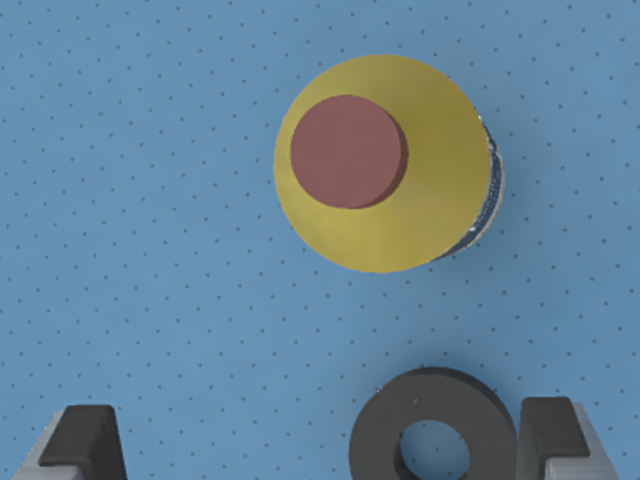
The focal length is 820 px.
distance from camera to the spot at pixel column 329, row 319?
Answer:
14.4 inches.
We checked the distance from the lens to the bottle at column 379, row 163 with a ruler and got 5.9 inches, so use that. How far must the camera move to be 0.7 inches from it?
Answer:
5.2 inches.
